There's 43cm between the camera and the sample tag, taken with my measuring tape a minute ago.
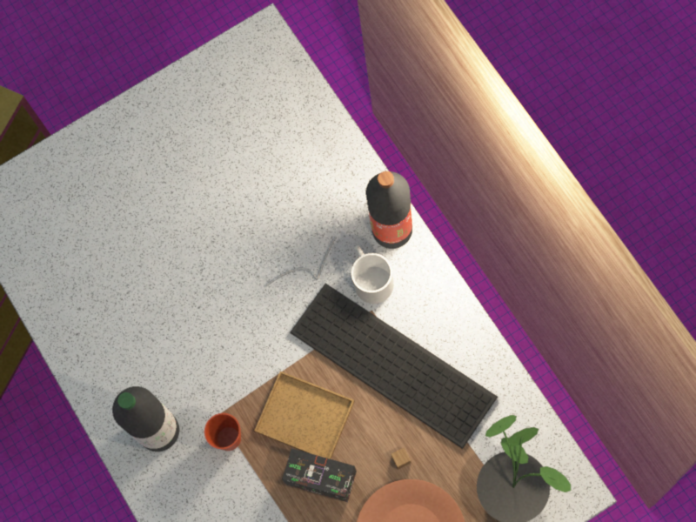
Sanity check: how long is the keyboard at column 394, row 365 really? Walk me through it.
Depth ≈ 296.2 cm
Edges: (308, 308), (479, 422)
Size in the image = √((479 − 308)² + (422 − 308)²) = 206 px
Focal length ≈ 1430 px
Actual size = depth × size in the image / focal length = 296.2 × 206 / 1430 = 42.7 cm
